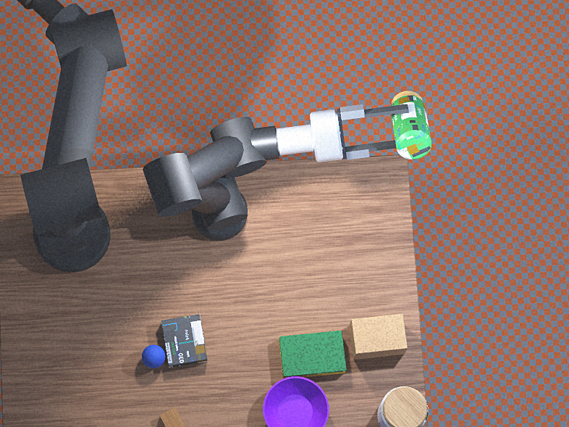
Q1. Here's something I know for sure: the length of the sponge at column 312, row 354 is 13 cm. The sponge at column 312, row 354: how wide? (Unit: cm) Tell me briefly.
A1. 9 cm

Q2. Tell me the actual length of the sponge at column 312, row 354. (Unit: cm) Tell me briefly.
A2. It's 13 cm long.

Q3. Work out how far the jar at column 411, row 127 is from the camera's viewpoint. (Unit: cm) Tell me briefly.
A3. 396 cm.

